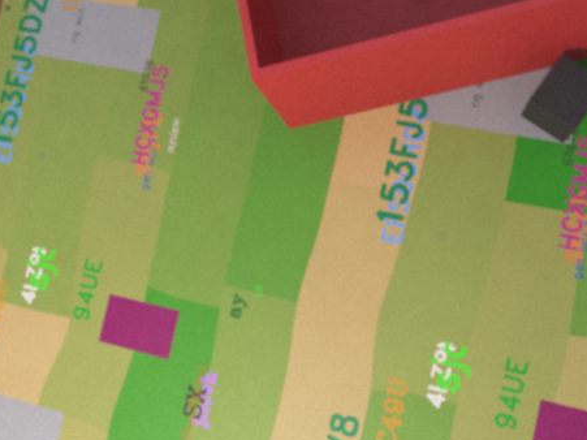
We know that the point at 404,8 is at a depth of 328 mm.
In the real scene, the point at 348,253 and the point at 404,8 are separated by 141 mm, point to point.
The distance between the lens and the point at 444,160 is 315 mm.
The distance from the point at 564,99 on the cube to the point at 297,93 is 130 mm.
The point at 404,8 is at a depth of 328 mm.
